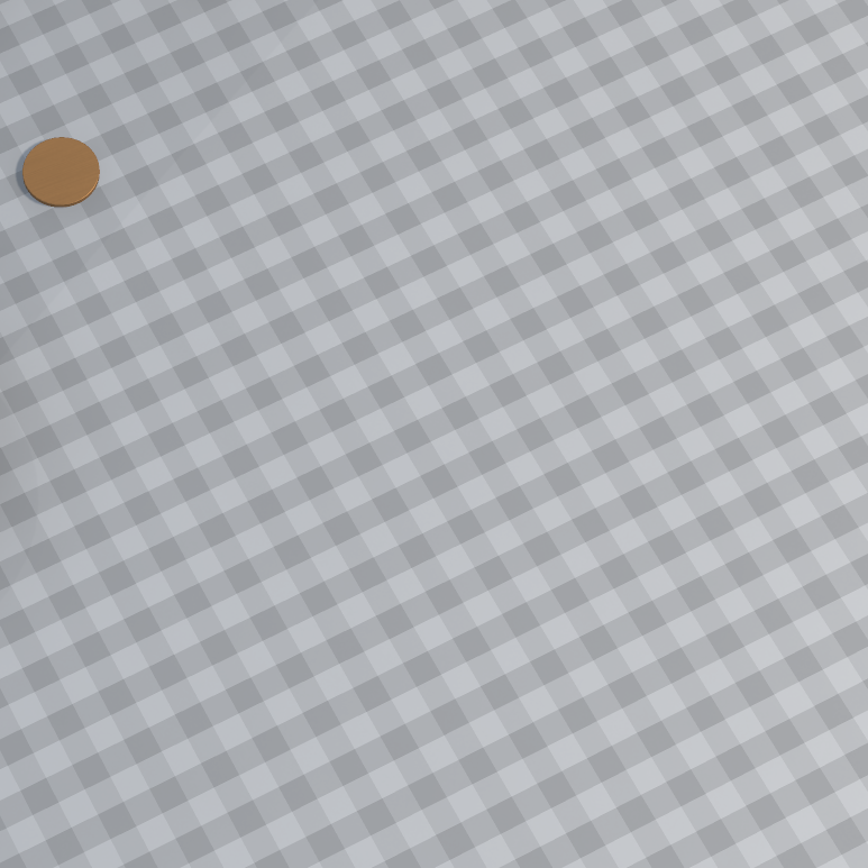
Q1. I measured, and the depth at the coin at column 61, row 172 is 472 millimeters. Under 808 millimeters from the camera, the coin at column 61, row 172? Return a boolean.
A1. true

